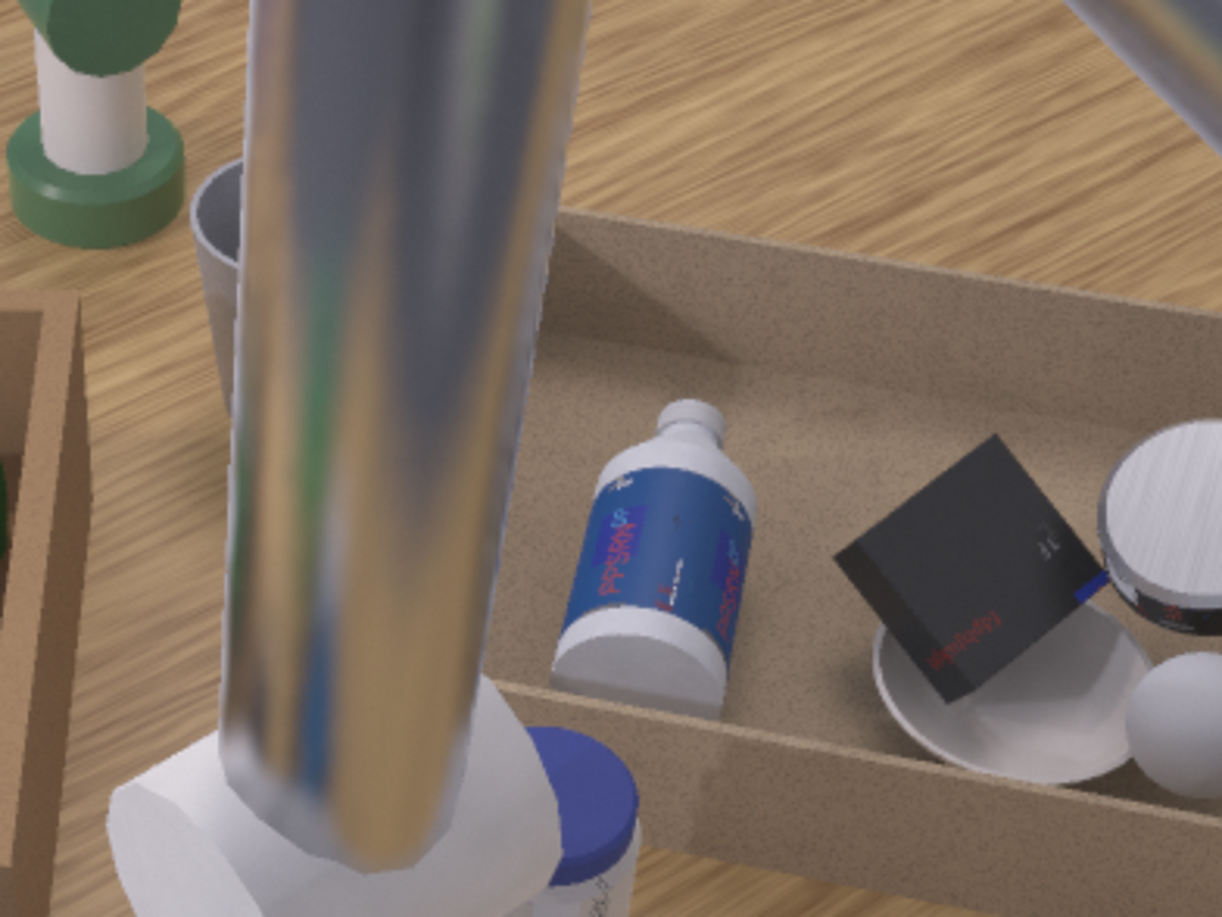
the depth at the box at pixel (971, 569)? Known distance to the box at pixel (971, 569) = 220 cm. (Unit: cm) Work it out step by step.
Depth ≈ 220.0 cm (your figure)
No estimate is needed, so the answer is 220.0 cm.
